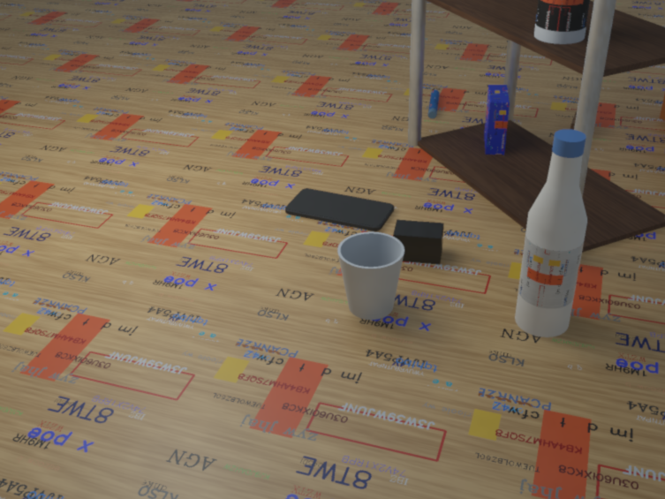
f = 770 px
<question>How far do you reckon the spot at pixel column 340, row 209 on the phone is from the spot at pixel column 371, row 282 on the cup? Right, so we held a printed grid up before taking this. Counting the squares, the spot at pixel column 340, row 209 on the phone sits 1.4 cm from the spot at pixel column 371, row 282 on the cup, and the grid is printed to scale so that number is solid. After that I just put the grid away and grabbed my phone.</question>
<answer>It looks closer to 25.6 cm, so I'd double-check that 1.4 cm.</answer>
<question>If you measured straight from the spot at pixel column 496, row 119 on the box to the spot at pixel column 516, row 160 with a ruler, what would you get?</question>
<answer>about 7.1 cm</answer>
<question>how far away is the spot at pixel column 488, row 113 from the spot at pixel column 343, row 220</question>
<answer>about 31 cm</answer>
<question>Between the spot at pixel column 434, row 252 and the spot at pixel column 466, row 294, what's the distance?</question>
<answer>about 7.6 cm</answer>
